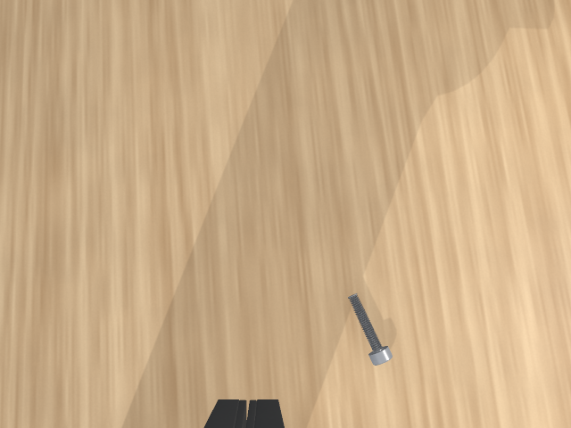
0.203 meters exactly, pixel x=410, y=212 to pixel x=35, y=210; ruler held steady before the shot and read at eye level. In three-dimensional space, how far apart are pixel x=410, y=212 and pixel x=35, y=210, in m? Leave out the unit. 0.203
